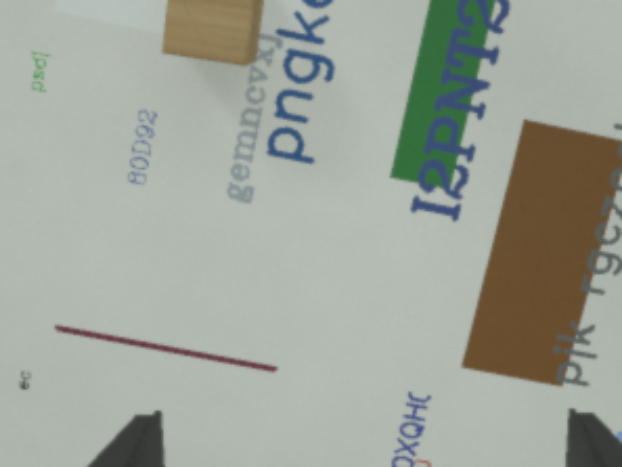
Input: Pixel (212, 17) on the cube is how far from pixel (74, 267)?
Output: That's roughly 9.6 cm.
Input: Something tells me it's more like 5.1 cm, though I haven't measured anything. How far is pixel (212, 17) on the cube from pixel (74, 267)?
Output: It's about 9.6 cm.
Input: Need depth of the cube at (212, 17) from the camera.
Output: That's 20.4 cm.
